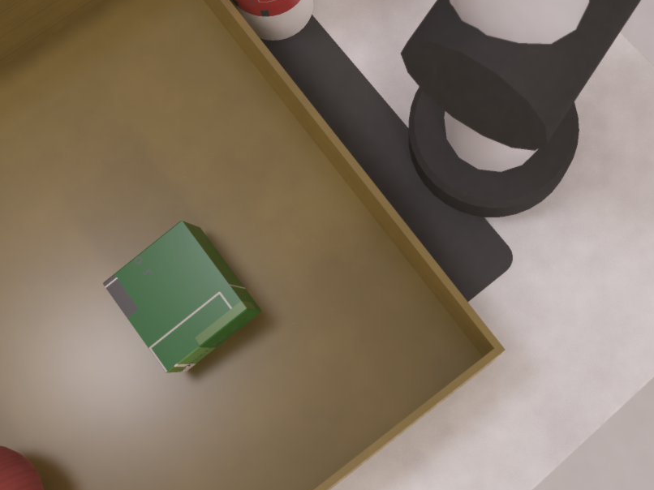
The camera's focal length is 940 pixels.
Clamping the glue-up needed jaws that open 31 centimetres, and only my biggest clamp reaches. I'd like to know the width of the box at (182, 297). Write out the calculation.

Depth ≈ 63.3 cm
Edge pixels: (136, 331), (226, 263)
Size in the image = sqrt((226 - 136)^2 + (331 - 263)^2) = 113 px
True size = depth * size in the image / focal length = 63.3 * 113 / 940 = 7.6 cm
